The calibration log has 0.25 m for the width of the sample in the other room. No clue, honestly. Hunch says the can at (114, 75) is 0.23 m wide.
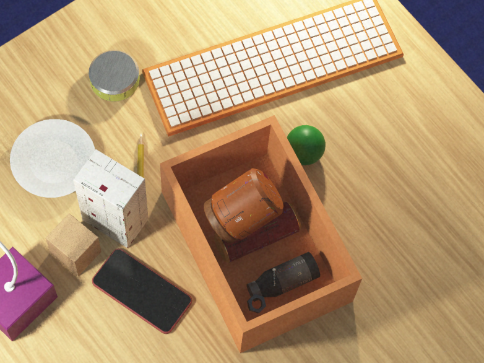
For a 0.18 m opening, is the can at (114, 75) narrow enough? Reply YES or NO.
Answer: YES
